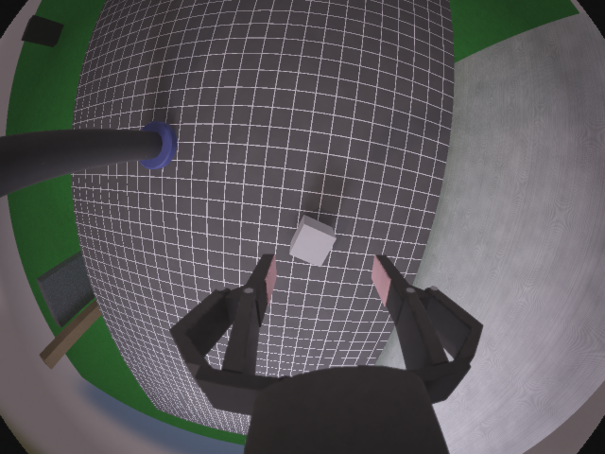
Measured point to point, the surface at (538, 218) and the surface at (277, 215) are 586 mm apart.
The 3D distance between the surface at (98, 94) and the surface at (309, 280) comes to 643 mm.
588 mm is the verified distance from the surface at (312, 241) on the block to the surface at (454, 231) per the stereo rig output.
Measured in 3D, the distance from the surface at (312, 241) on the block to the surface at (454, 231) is 588 mm.
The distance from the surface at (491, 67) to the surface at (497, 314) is 735 mm.
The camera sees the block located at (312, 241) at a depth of 335 mm.
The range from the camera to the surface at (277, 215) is 378 mm.
